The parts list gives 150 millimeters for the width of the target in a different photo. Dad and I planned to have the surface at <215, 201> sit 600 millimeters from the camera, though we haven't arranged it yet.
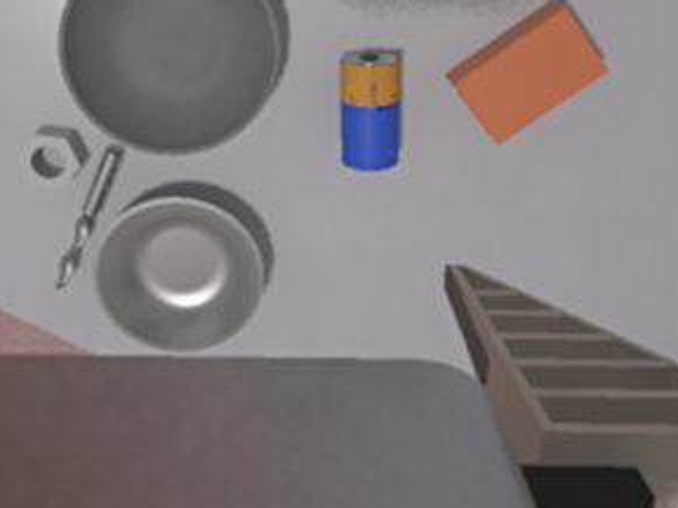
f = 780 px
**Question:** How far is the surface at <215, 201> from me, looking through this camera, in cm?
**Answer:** 47.2

